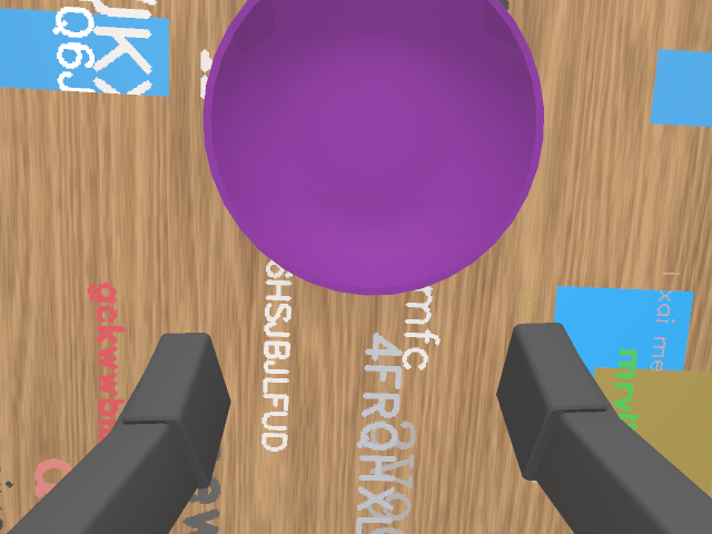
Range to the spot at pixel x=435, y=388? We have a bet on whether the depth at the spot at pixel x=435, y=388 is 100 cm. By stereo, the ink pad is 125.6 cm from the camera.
20.9 cm

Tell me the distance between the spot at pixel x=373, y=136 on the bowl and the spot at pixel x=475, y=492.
17.6 cm

